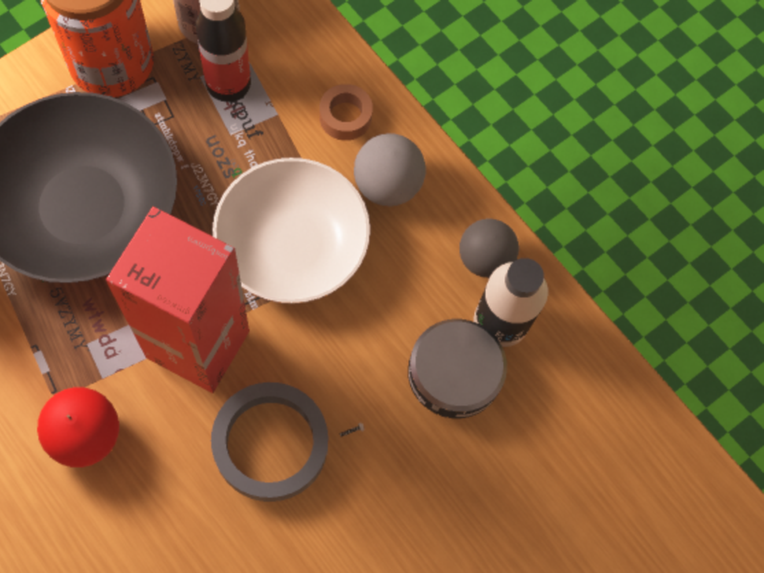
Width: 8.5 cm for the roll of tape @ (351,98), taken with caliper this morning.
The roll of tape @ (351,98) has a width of 8.5 cm.
